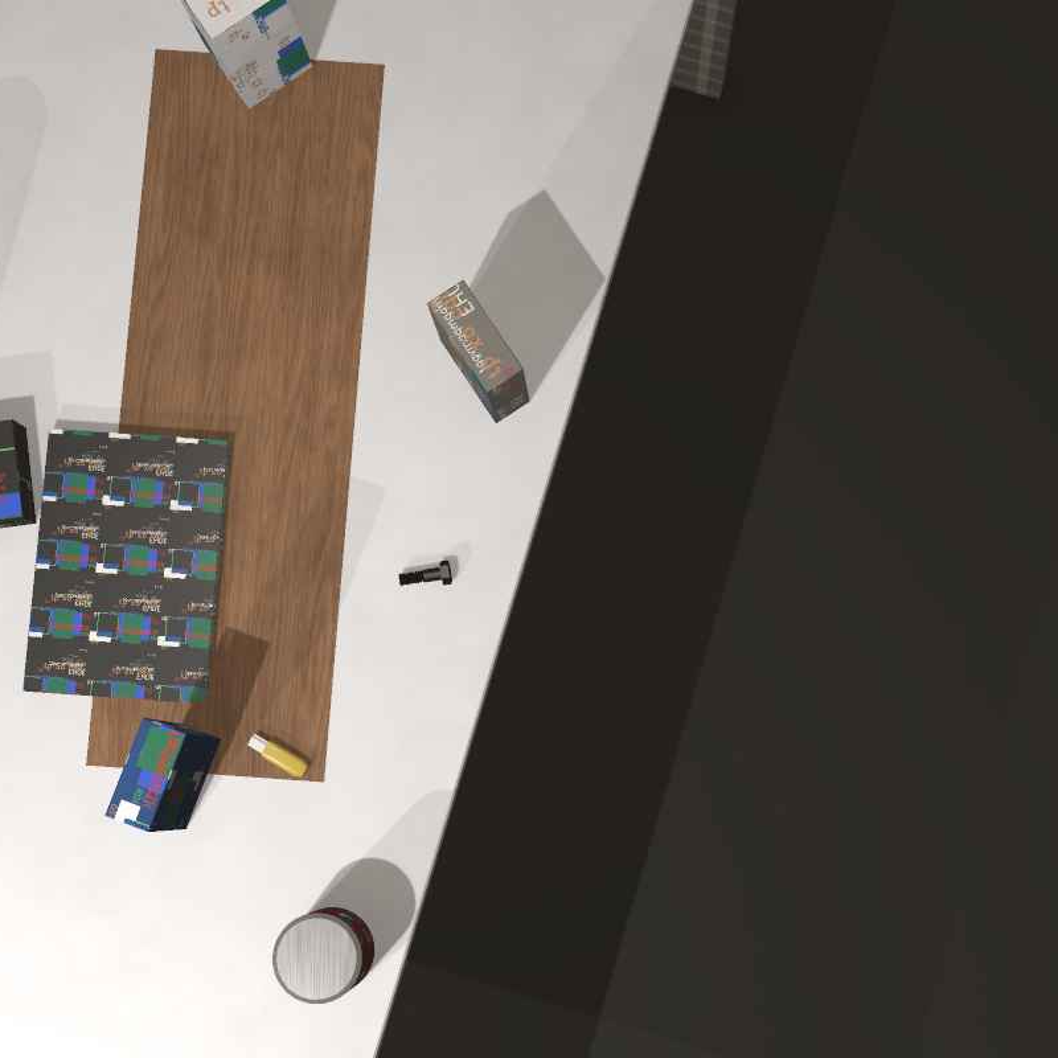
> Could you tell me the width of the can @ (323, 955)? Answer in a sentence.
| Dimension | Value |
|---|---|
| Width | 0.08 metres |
Measured across, the can @ (323, 955) comes to 0.08 metres.
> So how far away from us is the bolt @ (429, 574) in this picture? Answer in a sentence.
The bolt @ (429, 574) has a depth from the camera of 1.91 metres.
